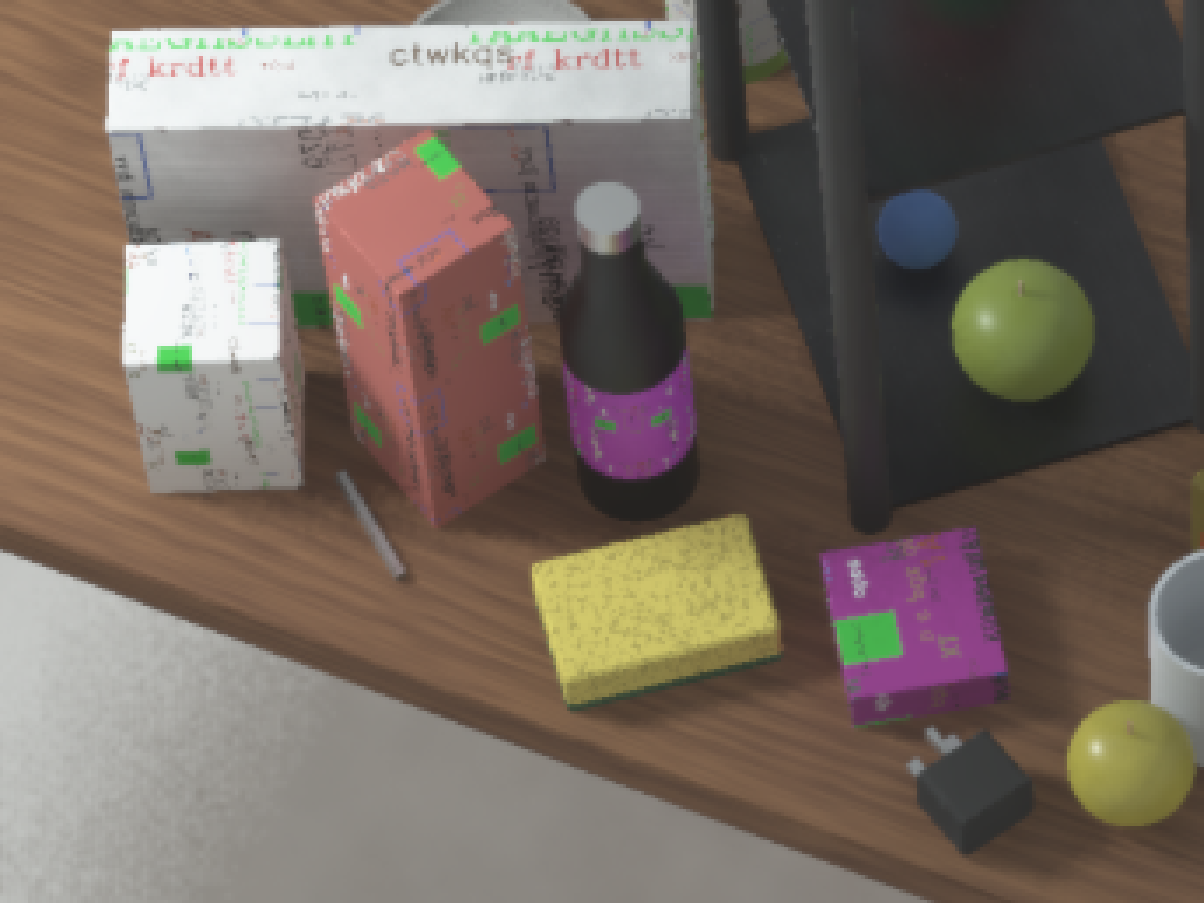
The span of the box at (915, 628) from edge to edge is 0.08 m.
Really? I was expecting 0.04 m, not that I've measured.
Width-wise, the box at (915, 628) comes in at 0.08 m.
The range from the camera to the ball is 4.48 m.
